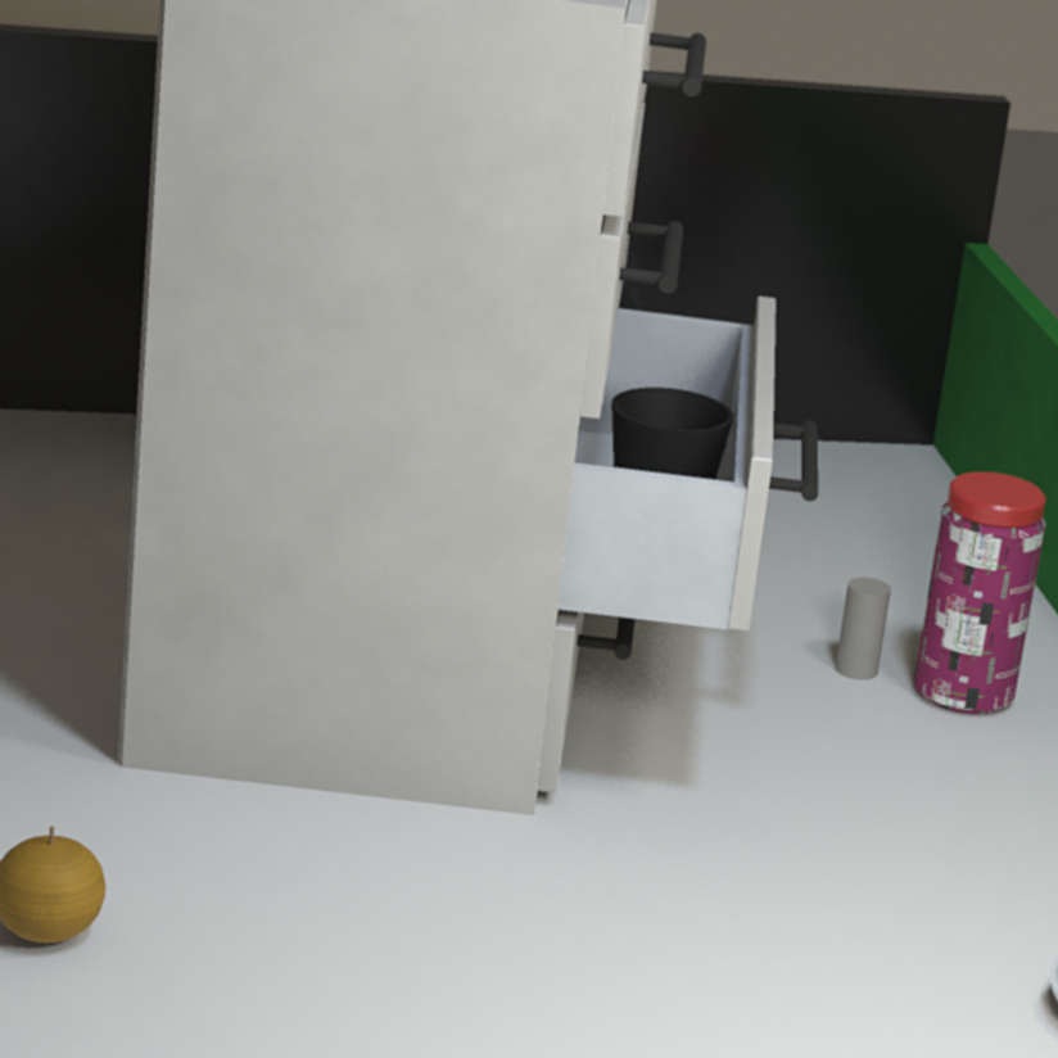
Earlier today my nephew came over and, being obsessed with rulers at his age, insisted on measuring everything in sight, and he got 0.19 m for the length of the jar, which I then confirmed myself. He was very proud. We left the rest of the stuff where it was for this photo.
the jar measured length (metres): 0.19
